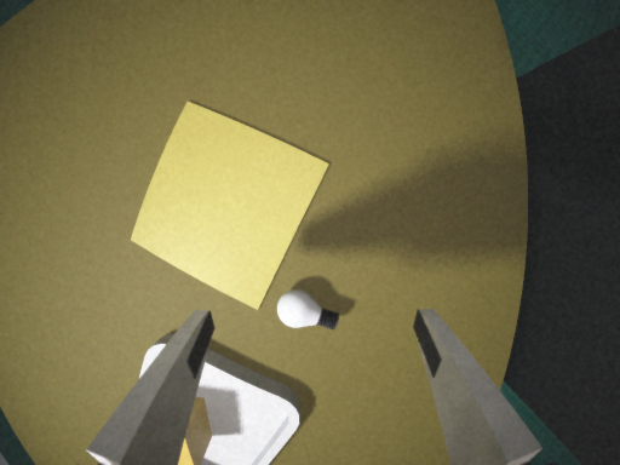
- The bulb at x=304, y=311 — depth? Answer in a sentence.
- The bulb at x=304, y=311 is at a depth of 6.4 inches.
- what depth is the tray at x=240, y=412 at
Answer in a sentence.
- The depth at the tray at x=240, y=412 is 7.7 inches.
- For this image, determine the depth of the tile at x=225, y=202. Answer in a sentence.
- The distance from the camera to the tile at x=225, y=202 is 6.9 inches.
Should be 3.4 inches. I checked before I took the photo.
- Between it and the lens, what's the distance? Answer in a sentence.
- Relative to the camera, the tile at x=225, y=202 sits at a depth of 3.4 inches.
